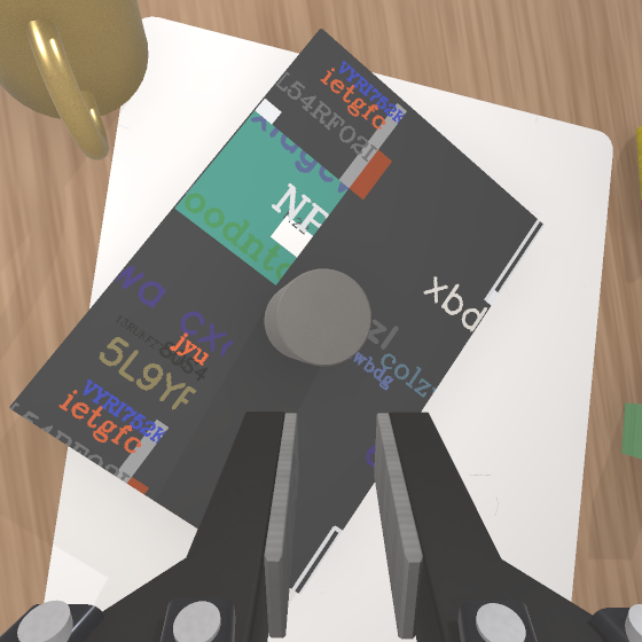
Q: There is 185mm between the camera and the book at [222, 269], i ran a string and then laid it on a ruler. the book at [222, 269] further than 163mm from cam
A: yes
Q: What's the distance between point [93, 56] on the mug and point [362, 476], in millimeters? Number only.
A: 187
